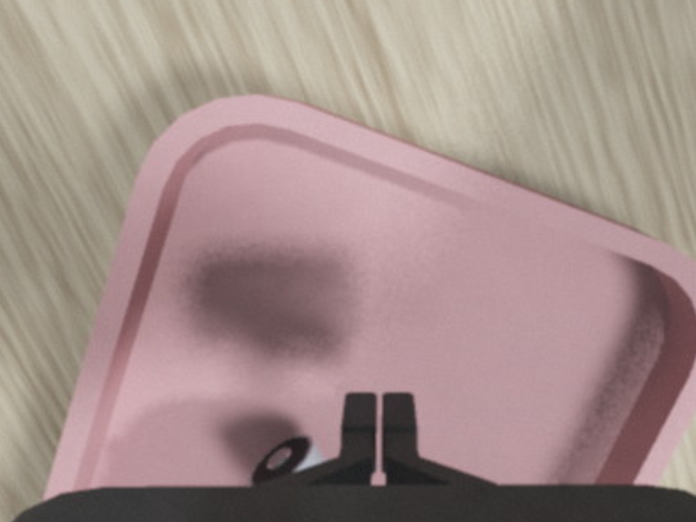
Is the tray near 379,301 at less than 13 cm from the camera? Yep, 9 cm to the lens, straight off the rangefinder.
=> yes
